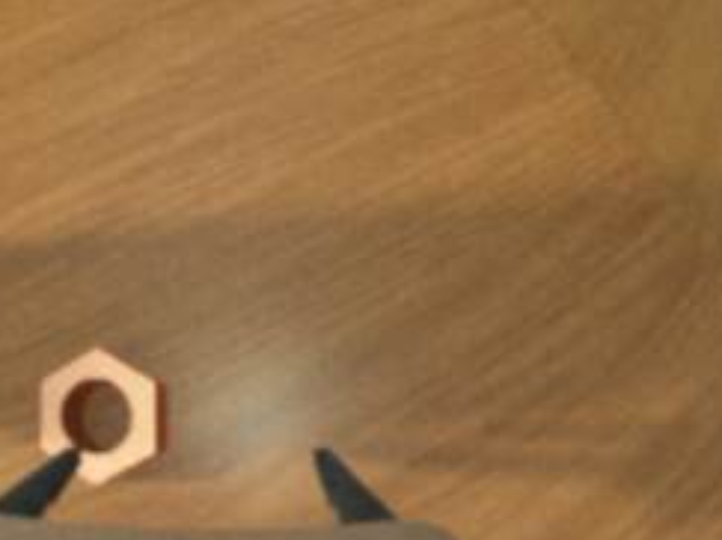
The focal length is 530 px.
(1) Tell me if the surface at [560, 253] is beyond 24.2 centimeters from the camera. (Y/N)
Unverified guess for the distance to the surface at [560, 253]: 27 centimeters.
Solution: N
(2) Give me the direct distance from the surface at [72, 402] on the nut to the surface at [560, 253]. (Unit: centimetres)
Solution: 18.9 centimeters
